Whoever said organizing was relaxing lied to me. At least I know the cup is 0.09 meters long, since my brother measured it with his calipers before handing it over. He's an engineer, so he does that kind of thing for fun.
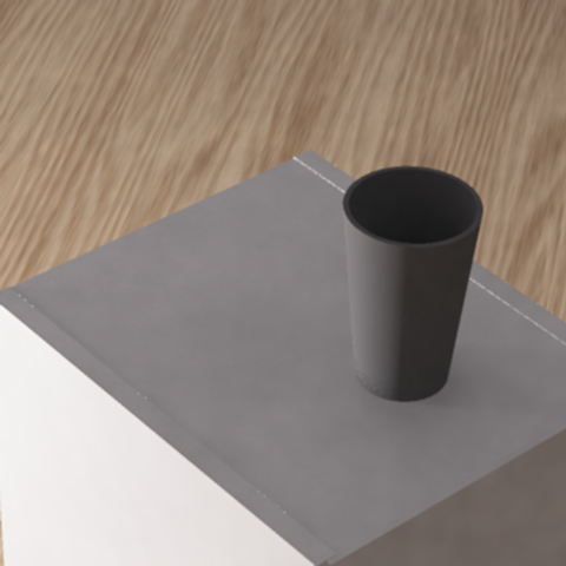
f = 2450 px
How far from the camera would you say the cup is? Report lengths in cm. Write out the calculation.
Real span = 9.0 cm, as given
Edge pixels: (413, 166), (413, 400)
Span in pixels = 400 − 166 = 234 px
Distance = focal length × real span ÷ span in pixels = 2450 × 9.0 ÷ 234 = 94.2 cm
